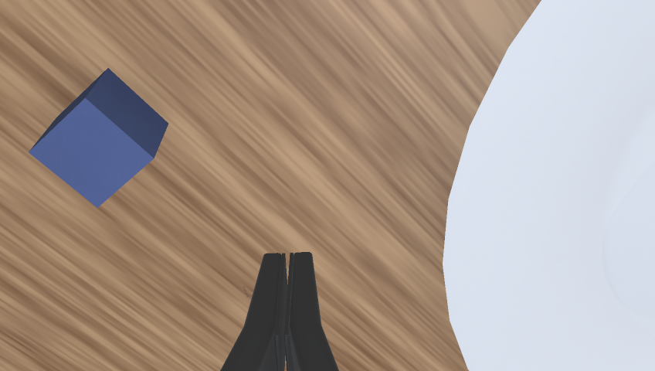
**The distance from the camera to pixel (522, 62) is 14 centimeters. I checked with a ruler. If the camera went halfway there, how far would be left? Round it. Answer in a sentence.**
It works out to 7 centimeters.

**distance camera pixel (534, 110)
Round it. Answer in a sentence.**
That's 15 centimeters.

